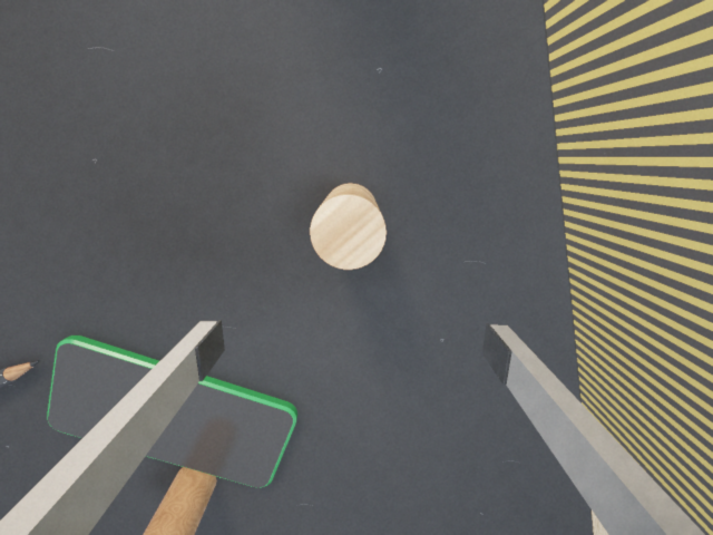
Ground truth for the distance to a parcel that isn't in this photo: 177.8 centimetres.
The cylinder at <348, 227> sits 13.4 centimetres from the camera.
